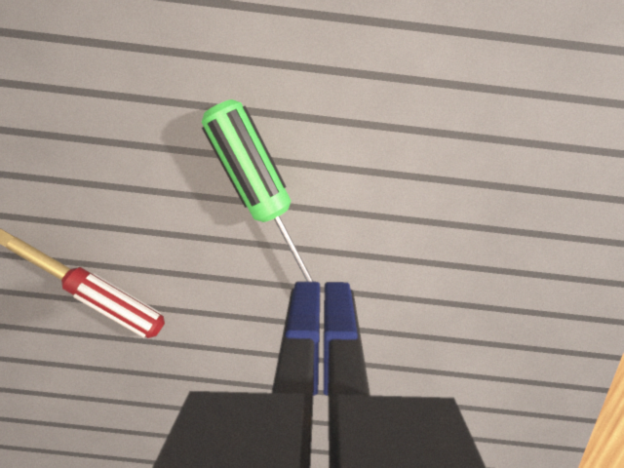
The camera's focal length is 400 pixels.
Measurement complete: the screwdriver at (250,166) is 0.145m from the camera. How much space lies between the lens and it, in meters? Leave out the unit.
0.145
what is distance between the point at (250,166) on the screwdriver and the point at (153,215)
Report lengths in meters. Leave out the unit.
0.053
